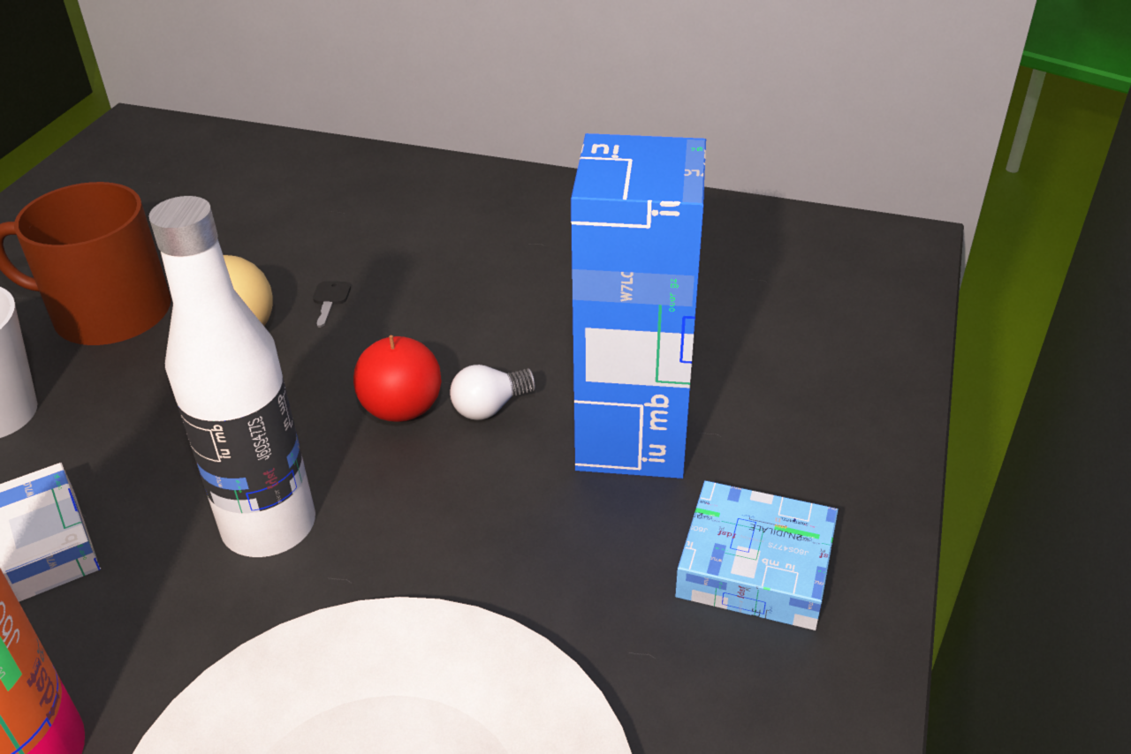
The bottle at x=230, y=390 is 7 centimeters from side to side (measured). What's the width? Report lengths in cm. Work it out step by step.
Physical span ≈ 7.0 cm (your figure)
So the width is 7.0 cm.
